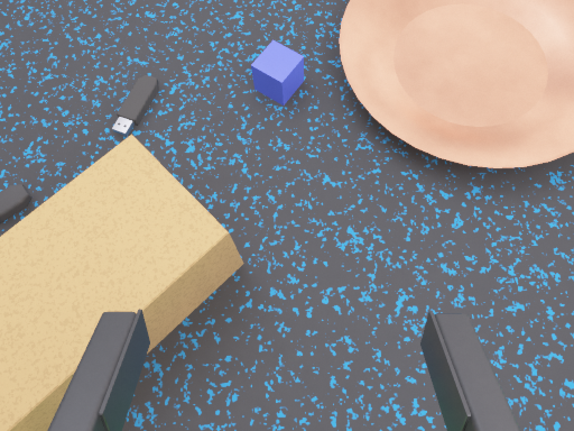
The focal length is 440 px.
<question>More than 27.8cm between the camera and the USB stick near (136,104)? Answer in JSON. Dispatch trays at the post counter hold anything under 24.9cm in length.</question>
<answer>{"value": true}</answer>
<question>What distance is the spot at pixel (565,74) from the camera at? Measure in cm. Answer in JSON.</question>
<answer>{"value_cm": 33.5}</answer>
